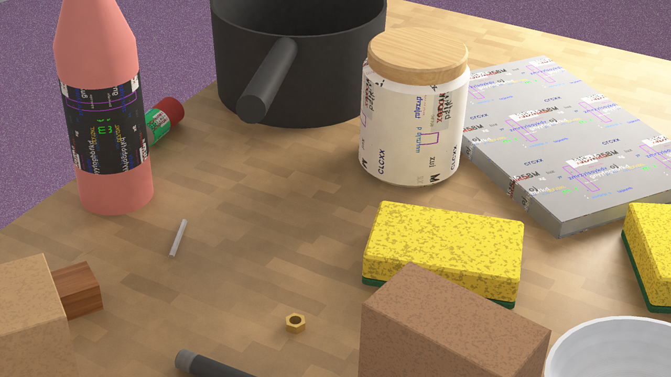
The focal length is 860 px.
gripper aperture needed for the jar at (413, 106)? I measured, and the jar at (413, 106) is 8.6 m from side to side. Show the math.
8.6 m can't be right, so I'll go by the picture.
Depth ≈ 71.2 cm
Endpoints: (361, 100), (464, 113)
Span in the image = √((464 − 361)² + (113 − 100)²) = 104 px
Real span = depth × span in the image / focal length = 71.2 × 104 / 860 = 8.6 cm
